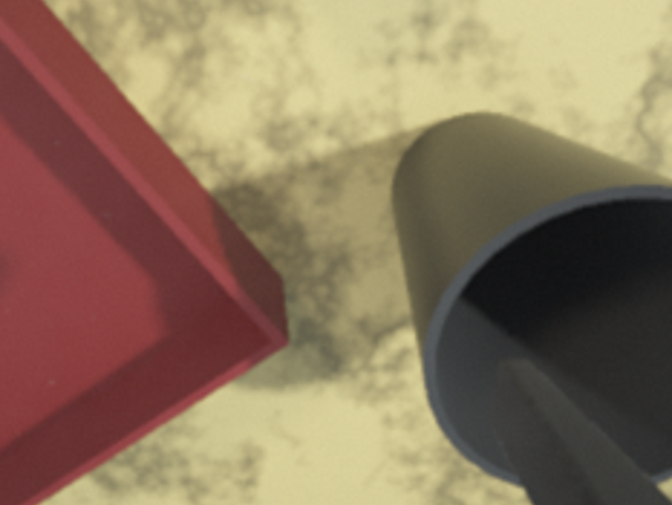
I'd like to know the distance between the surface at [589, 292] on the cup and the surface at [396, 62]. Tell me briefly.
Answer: ~10 cm
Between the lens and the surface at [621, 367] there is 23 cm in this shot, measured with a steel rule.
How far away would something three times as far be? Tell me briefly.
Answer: Going by the figure you gave, it's 69 cm.
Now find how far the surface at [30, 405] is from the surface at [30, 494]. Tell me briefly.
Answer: Straight line: 4.3 cm.
